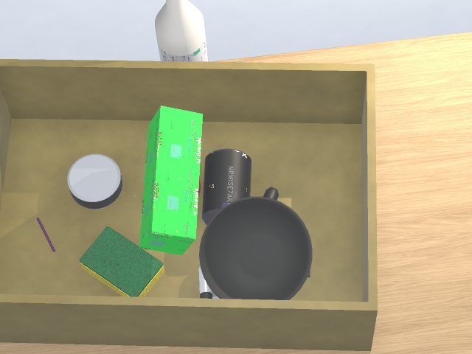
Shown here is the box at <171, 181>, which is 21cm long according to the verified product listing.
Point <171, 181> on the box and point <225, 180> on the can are 11cm apart.
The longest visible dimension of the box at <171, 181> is 21cm.
